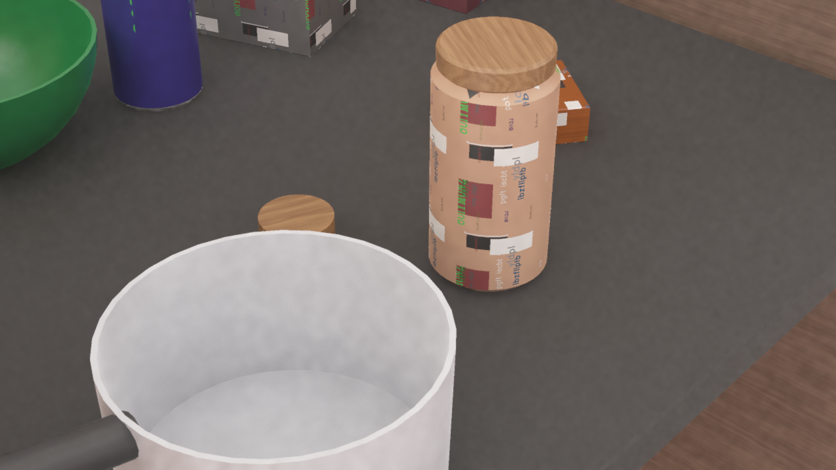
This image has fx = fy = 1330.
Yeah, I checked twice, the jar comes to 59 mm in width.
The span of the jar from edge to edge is 59 mm.
